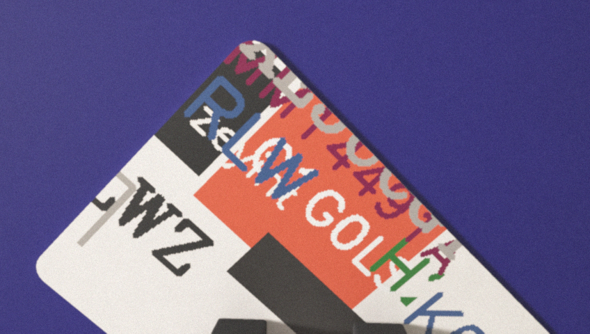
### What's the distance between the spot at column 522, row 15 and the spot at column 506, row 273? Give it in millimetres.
approx. 40 millimetres

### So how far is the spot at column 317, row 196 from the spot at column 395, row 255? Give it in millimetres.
approx. 16 millimetres

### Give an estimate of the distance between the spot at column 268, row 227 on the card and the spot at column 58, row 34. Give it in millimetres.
approx. 43 millimetres

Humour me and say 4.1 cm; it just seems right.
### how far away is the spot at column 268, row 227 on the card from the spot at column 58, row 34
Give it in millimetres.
approx. 43 millimetres

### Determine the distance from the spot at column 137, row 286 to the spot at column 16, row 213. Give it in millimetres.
approx. 23 millimetres

